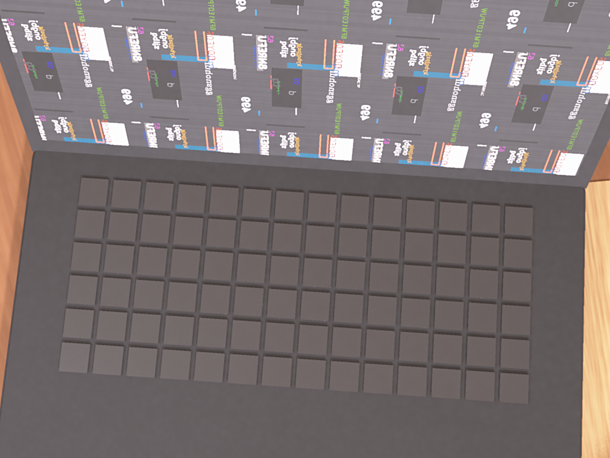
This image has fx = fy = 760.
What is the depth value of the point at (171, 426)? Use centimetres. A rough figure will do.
43 centimetres
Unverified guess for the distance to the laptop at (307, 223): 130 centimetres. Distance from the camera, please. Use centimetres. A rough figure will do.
44 centimetres
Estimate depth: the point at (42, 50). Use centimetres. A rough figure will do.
39 centimetres
